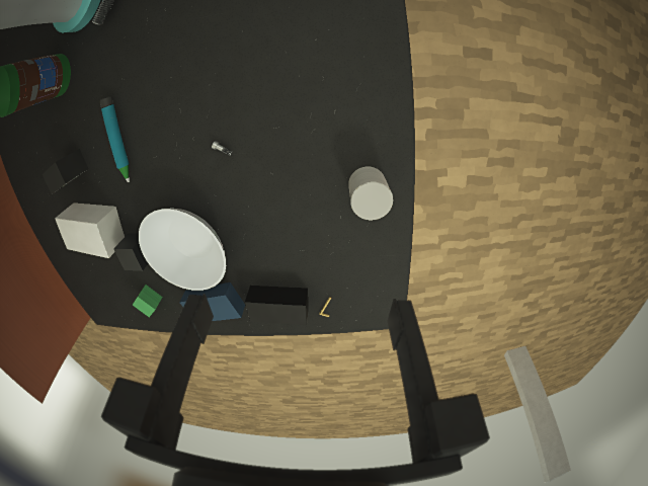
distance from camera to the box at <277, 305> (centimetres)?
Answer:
36.6 centimeters
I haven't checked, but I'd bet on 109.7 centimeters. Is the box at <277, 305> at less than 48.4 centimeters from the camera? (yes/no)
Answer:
yes
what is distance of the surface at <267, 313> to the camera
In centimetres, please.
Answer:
37.7 centimeters
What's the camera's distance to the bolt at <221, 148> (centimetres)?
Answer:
27.1 centimeters
